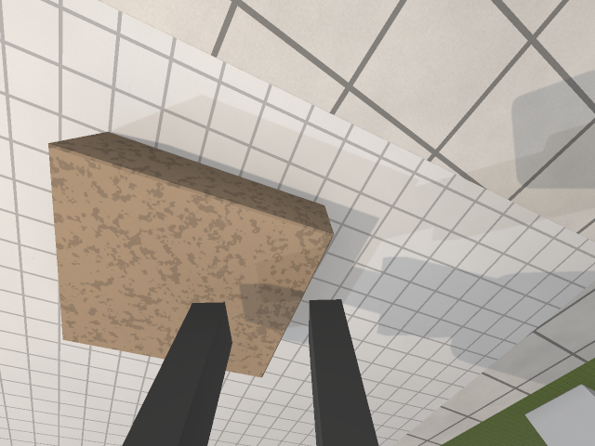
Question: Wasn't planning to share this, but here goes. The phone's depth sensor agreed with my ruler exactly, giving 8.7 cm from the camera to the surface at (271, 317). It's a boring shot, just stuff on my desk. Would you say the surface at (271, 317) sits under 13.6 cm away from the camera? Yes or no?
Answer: Yes

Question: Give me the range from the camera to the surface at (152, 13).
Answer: 6.6 cm

